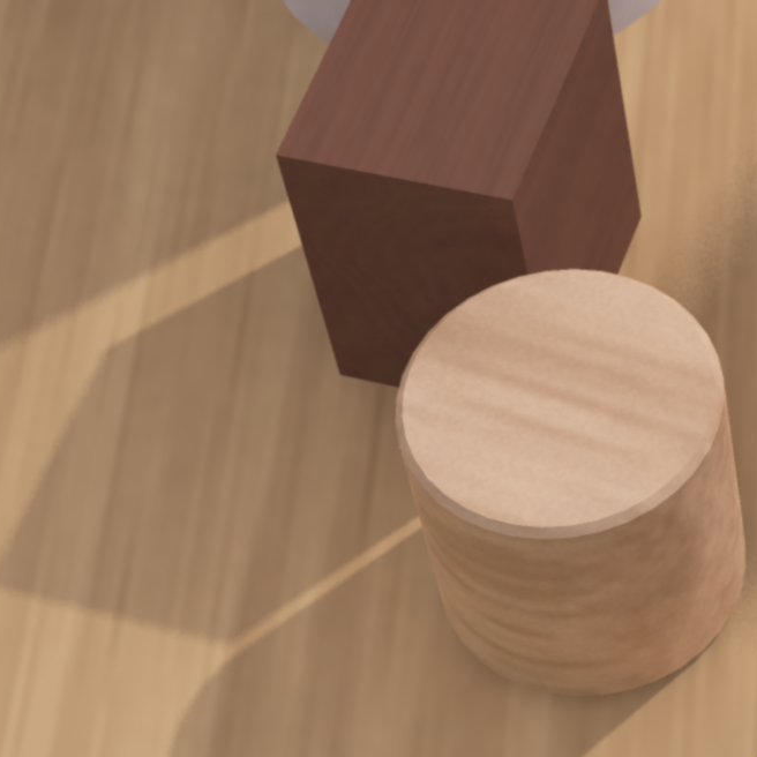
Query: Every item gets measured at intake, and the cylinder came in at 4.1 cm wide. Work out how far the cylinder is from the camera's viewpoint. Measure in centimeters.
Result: 40.9
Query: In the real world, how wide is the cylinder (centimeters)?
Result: 4.1
